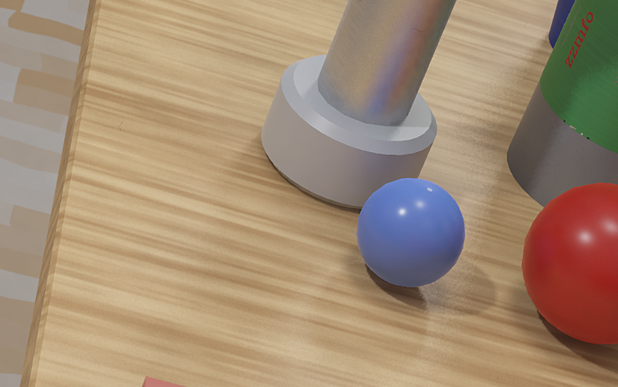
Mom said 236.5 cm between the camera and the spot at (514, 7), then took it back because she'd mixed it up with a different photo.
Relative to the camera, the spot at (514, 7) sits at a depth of 114.2 cm.
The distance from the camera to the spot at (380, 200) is 89.4 cm.
